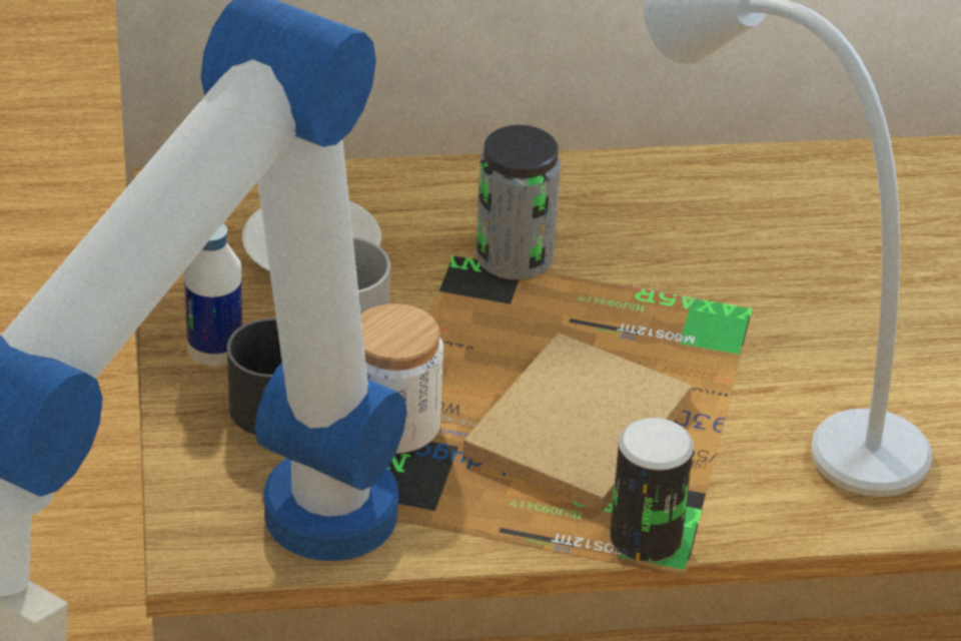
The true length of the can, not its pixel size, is 0.13m.
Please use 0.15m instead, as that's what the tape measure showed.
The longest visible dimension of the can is 0.15m.
